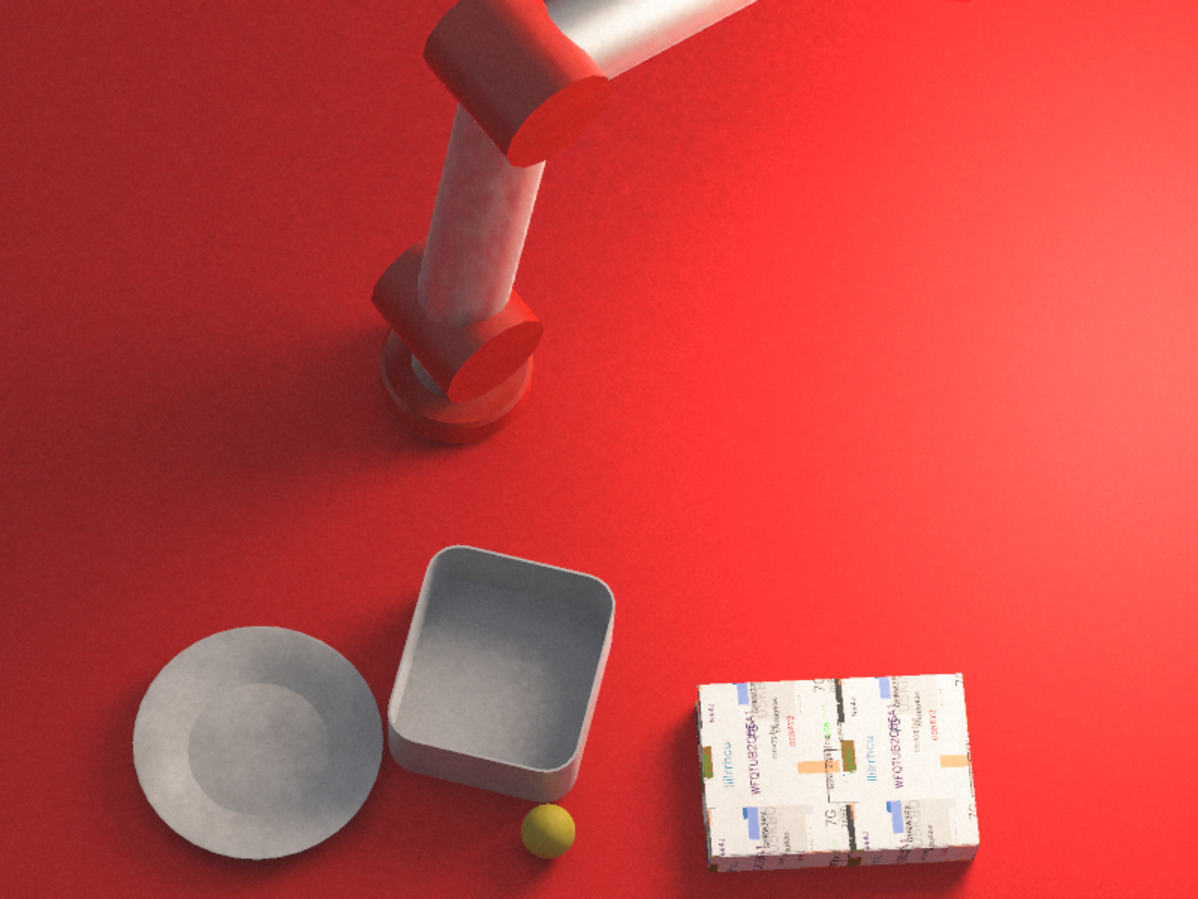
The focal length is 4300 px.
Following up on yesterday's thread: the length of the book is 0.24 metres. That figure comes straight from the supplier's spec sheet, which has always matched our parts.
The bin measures 0.18 metres across.
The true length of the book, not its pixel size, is 0.24 metres.
